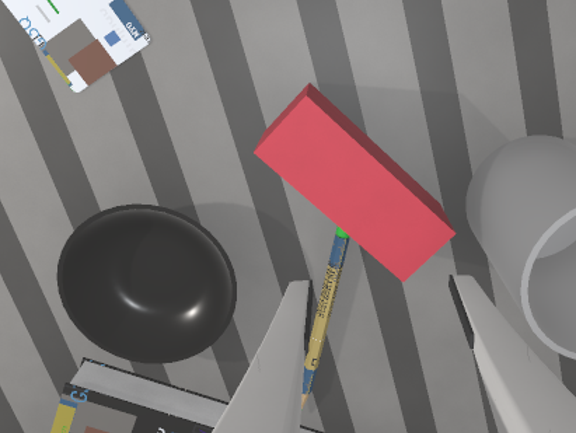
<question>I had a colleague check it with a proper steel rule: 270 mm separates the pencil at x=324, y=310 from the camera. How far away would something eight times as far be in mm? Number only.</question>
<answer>2160</answer>
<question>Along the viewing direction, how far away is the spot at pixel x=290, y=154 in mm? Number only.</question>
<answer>215</answer>
